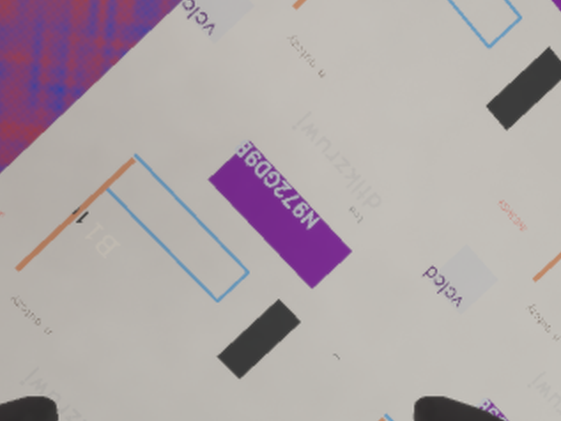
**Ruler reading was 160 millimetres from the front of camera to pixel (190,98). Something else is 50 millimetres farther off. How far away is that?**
210 millimetres.

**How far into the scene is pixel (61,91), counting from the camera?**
Around 158 millimetres.

